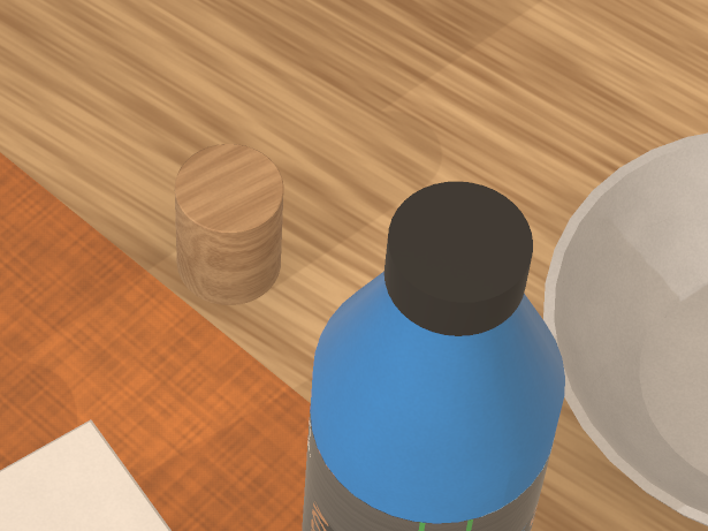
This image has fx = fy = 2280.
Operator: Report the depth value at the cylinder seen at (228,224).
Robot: 63.6 cm
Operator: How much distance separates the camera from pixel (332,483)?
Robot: 52.2 cm
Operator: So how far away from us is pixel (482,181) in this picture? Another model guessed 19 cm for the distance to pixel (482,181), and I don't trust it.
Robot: 69.6 cm
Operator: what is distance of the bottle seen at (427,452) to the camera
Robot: 49.3 cm
